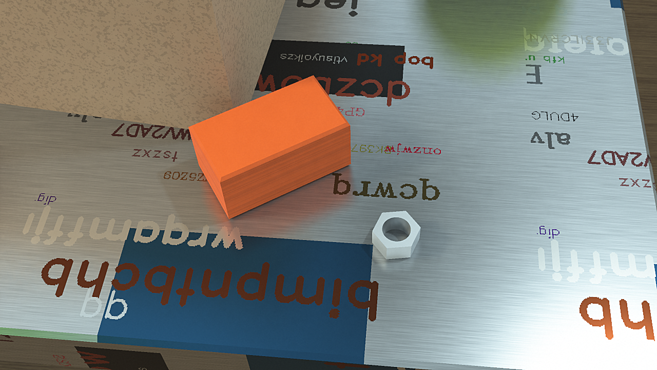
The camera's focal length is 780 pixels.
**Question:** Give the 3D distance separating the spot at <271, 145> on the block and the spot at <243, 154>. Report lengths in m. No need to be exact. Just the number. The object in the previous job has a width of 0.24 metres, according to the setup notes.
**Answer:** 0.01

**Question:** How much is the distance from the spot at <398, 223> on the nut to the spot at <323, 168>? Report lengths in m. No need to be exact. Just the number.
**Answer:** 0.04

